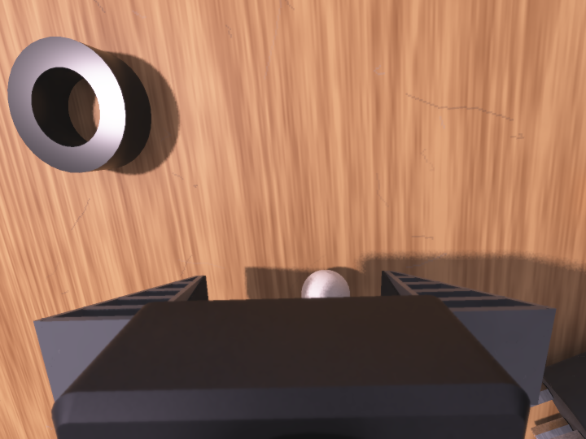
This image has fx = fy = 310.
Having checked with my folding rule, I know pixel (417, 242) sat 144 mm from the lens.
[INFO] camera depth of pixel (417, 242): 144 mm.
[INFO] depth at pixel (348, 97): 133 mm.
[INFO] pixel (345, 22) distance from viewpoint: 126 mm.
